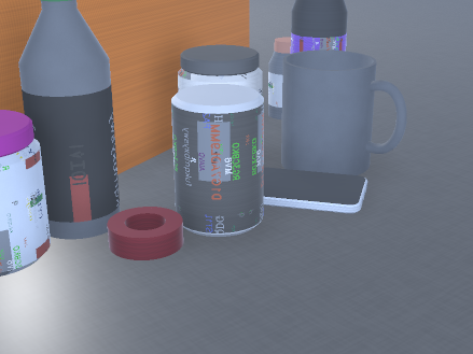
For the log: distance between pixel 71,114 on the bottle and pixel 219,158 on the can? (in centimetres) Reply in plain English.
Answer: Just about 11.6 centimeters.
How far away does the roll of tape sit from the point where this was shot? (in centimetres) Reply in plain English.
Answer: The camera is 57 centimeters from the roll of tape.
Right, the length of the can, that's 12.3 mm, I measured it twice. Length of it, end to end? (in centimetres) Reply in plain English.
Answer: That 12.3 mm doesn't fit this picture. I'd estimate 12.3 centimeters.
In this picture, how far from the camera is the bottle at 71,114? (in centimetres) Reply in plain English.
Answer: Approximately 57.1 centimeters.
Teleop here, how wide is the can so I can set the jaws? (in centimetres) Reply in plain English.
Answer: 7.1 centimeters, roughly.
